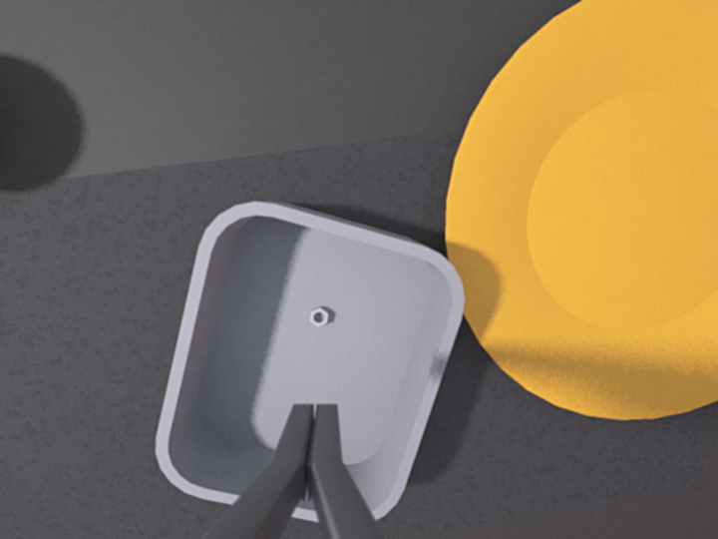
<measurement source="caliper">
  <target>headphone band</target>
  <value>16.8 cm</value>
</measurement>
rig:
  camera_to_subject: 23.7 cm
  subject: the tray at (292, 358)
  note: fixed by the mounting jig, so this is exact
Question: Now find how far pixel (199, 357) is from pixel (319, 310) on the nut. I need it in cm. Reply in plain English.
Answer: Measured point to point, pixel (319, 310) on the nut and pixel (199, 357) are 6.9 cm apart.

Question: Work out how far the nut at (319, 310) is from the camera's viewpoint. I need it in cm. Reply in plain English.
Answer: The distance between the lens and the nut at (319, 310) is 22.8 cm.

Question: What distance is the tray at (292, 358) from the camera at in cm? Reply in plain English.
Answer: The camera is separated from the tray at (292, 358) by 23.7 cm.

